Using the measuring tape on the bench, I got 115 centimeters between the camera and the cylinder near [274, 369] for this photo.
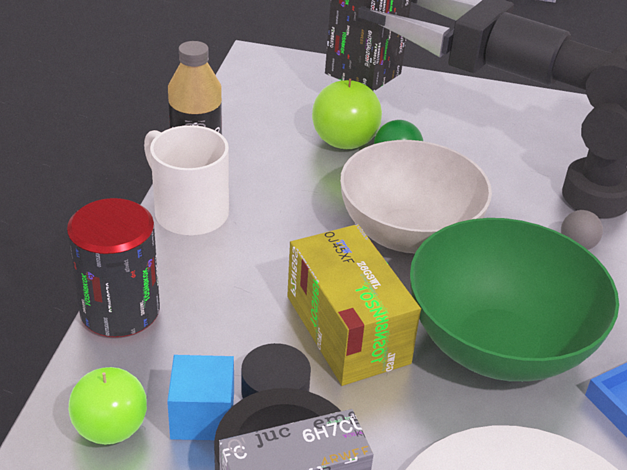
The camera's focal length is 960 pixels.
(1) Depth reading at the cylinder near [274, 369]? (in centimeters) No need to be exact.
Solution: 115 centimeters
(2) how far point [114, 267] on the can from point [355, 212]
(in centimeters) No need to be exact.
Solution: around 35 centimeters
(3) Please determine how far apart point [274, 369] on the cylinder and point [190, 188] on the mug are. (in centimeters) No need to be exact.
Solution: around 32 centimeters
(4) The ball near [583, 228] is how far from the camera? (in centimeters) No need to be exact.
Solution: around 137 centimeters
